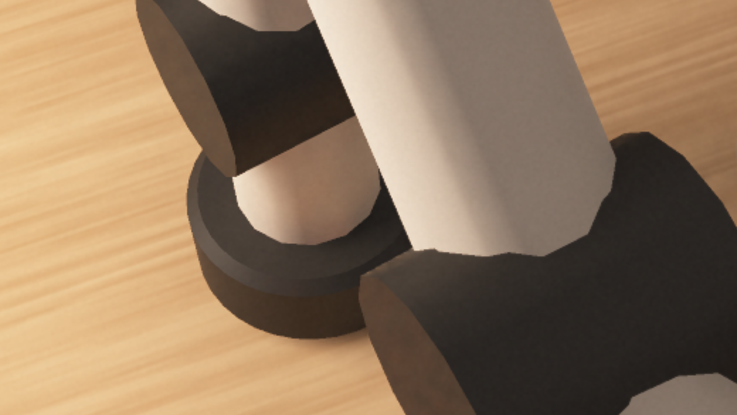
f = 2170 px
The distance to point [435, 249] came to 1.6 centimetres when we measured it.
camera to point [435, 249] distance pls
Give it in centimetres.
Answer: I think there's been a mix-up: it looks like 43.4 centimetres, not 1.6 centimetres.
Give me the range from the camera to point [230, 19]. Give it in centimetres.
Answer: 60.1 centimetres
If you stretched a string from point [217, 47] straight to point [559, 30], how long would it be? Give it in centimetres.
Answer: 18 centimetres
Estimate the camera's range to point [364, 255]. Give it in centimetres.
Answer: 68.3 centimetres
